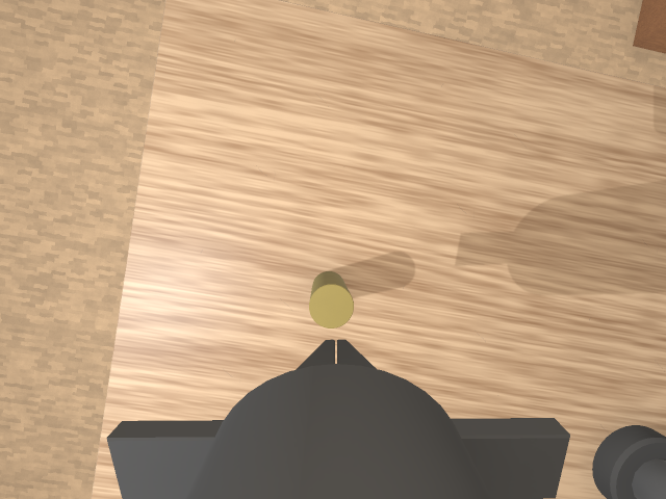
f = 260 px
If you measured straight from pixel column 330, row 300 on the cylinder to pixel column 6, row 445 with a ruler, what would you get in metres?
Approx. 1.825 m
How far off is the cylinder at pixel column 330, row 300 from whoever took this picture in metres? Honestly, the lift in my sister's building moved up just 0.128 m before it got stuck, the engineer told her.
Approx. 0.184 m
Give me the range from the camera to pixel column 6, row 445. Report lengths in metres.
Approx. 1.096 m
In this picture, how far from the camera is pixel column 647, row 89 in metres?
Approx. 0.261 m
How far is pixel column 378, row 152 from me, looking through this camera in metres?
Approx. 0.252 m
